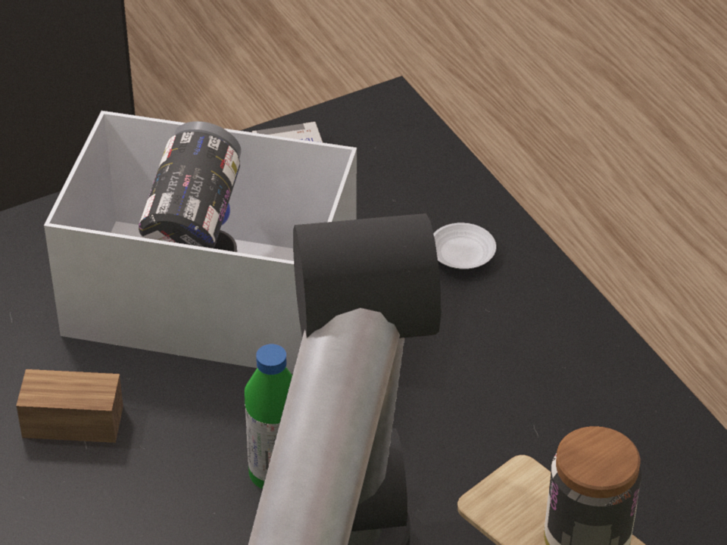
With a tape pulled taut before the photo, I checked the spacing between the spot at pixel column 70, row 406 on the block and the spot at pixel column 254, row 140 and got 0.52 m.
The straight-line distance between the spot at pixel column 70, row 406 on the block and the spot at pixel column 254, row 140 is 0.52 m.
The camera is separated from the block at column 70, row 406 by 2.78 m.
